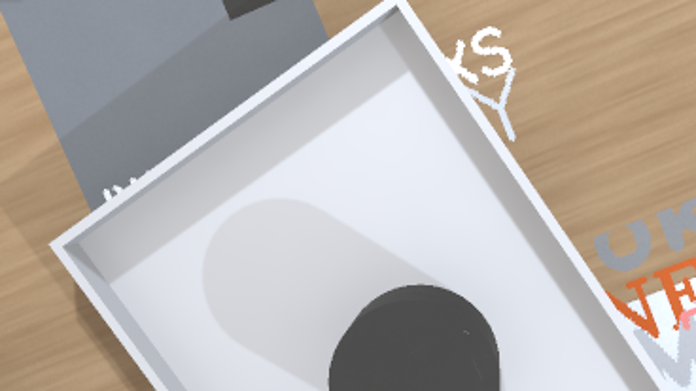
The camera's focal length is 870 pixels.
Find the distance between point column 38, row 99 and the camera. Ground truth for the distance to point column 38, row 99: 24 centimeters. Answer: 24 centimeters
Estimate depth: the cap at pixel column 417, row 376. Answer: 20.5 centimeters
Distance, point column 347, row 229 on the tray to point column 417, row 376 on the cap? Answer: 4.4 centimeters
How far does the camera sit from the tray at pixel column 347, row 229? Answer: 22.6 centimeters
